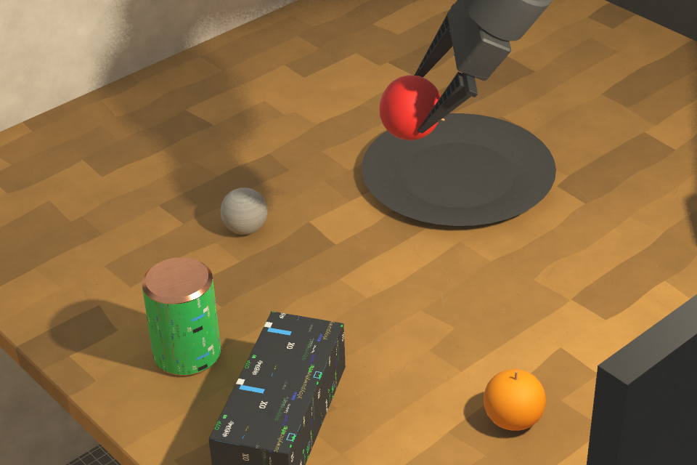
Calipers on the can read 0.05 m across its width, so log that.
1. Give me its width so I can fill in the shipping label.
0.05 m
